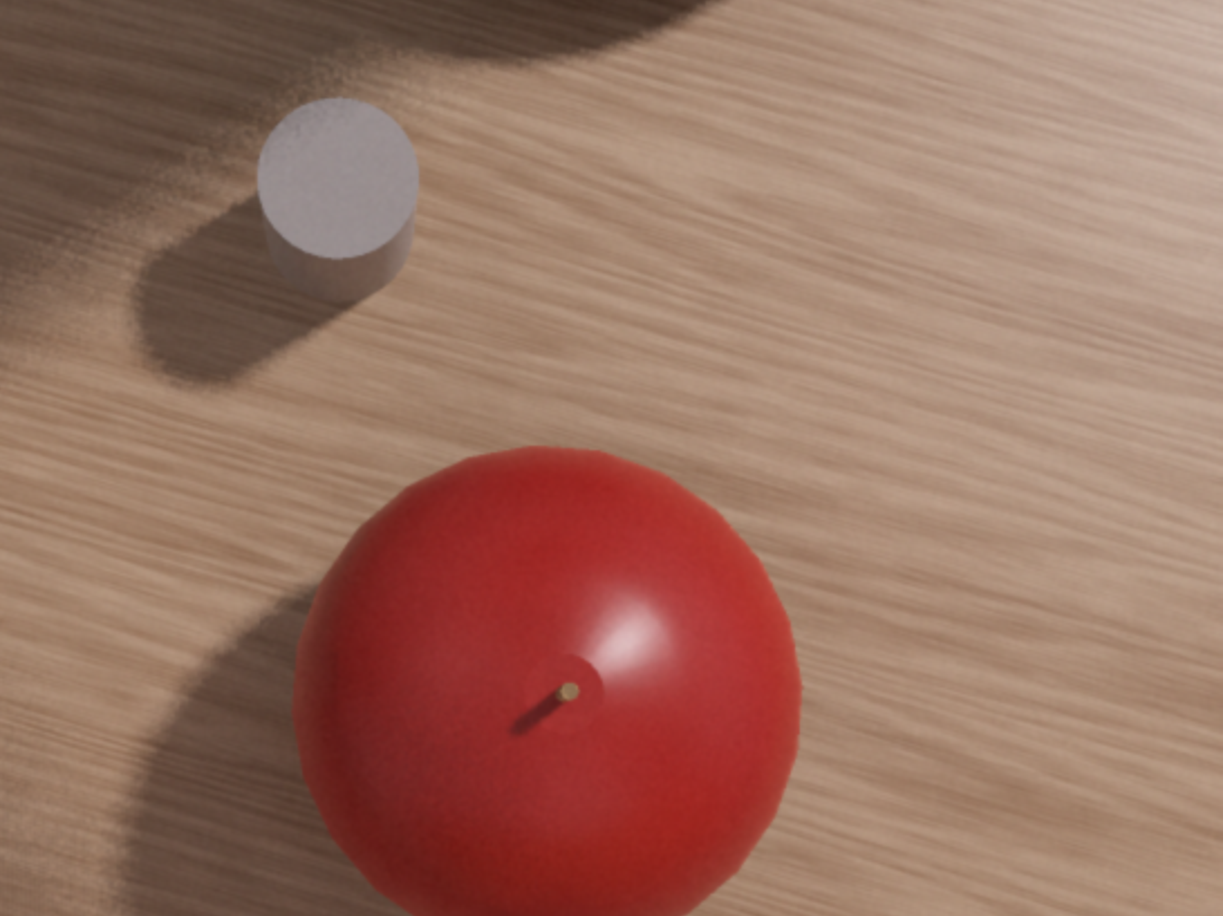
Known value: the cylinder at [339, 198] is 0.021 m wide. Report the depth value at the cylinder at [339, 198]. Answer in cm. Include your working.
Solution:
True span ≈ 2.1 cm, as given
Edges: (260, 200), (415, 200)
Span in the image = 415 - 260 = 155 px
Focal length ≈ 2470 px
Distance from the camera = focal length × true span / span in the image = 2470 × 2.1 / 155 = 33.5 cm
